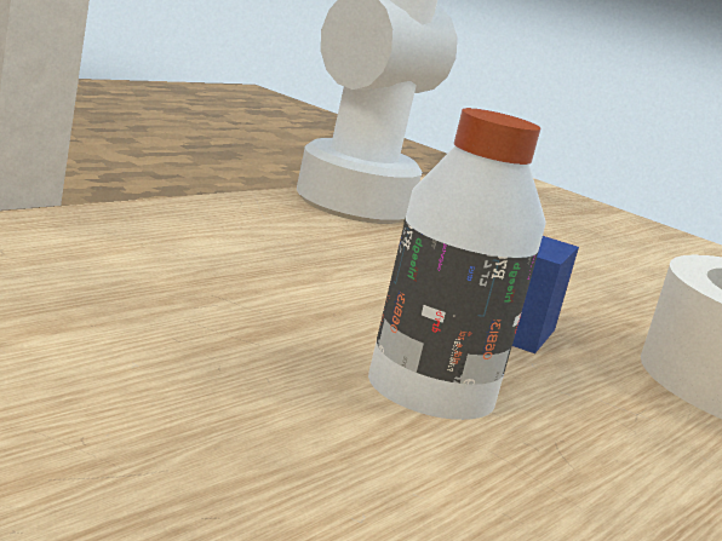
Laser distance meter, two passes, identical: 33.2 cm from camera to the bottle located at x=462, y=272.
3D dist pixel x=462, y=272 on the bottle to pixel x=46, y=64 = 265 cm
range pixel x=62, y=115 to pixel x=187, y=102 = 197.2 cm
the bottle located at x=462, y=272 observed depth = 33.2 cm
